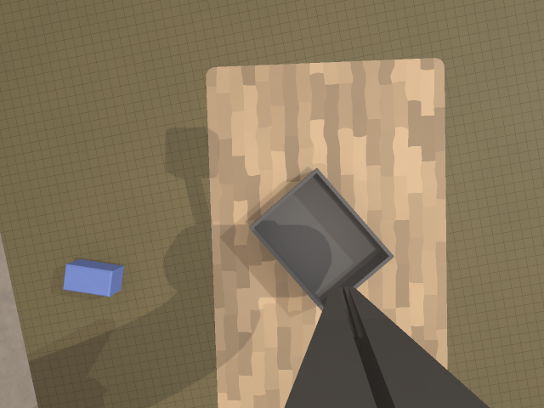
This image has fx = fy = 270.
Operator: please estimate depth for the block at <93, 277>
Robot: around 24.5 centimetres
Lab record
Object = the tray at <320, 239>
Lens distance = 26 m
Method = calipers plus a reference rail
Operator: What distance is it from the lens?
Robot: About 25.6 centimetres, going by the photo. Is 26 m a typo?
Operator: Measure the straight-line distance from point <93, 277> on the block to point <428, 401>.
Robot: around 26.8 centimetres
